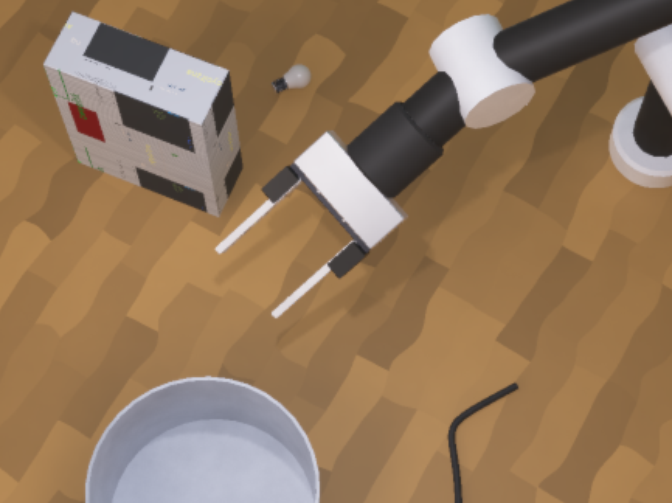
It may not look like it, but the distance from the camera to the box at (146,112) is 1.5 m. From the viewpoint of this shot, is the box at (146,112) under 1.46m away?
no

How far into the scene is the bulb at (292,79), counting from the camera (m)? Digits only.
1.7

